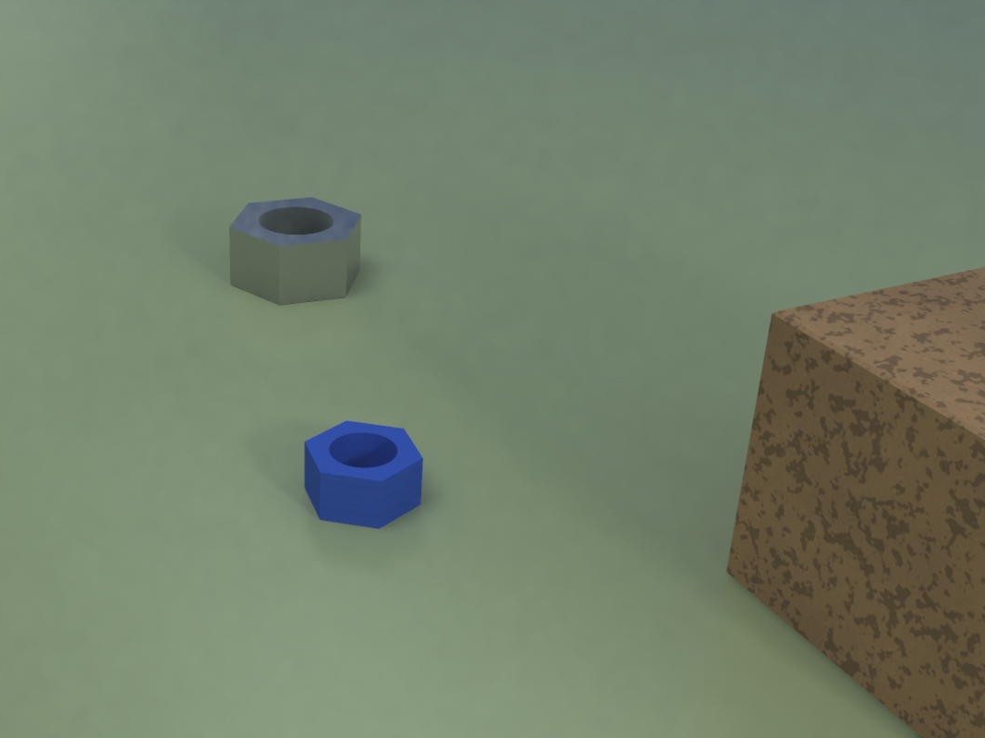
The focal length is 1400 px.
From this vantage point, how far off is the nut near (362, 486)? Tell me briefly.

The range from the camera to the nut near (362, 486) is 329 millimeters.

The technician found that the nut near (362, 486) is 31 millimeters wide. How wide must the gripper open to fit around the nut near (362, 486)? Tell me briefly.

In reality, the nut near (362, 486) is 31 millimeters wide.

